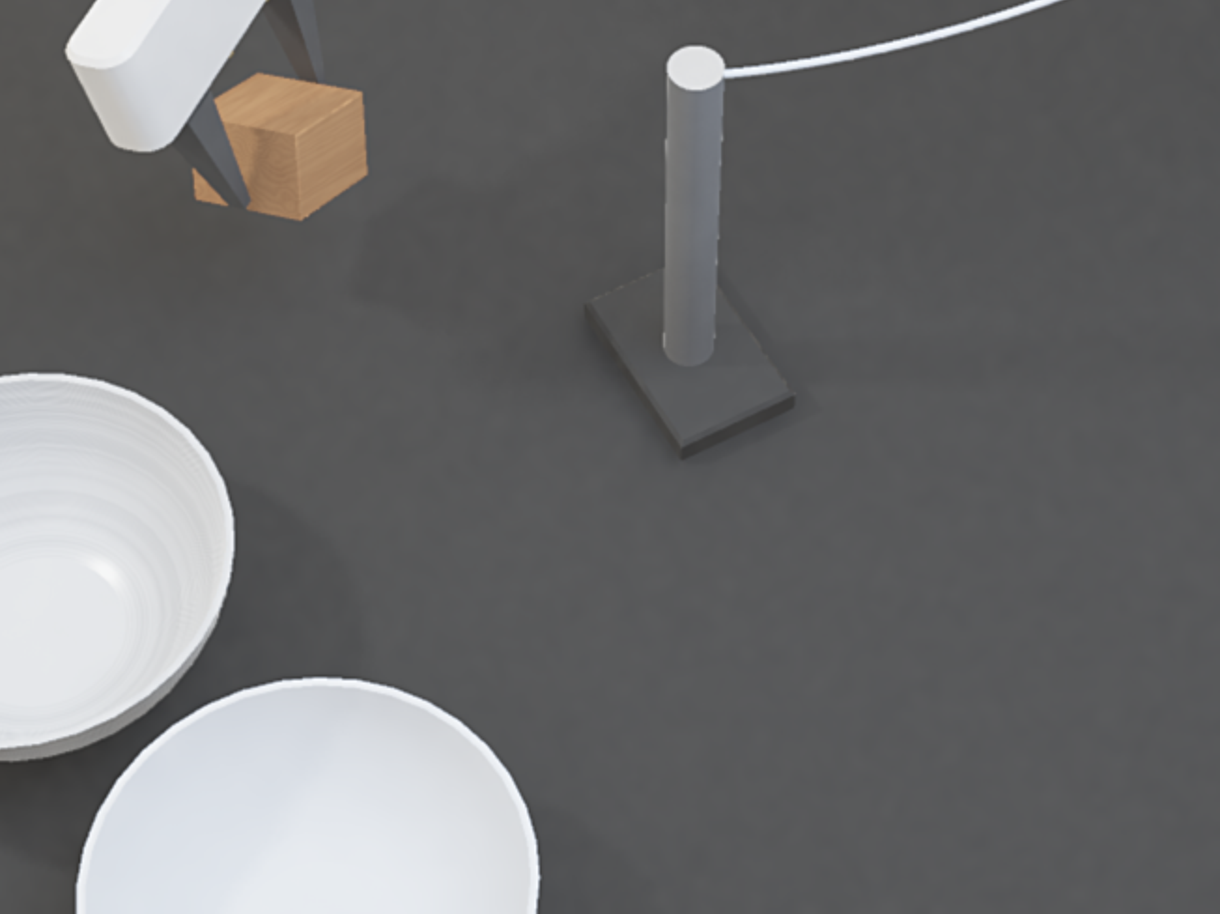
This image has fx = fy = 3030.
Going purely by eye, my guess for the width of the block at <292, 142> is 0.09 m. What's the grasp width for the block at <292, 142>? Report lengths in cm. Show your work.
Depth ≈ 134.4 cm
Opposite edges: (238, 159), (363, 121)
Size in the image = √((363 − 238)² + (159 − 121)²) = 131 px
True size = depth × size in the image ÷ focal length = 134.4 × 131 ÷ 3030 = 5.8 cm
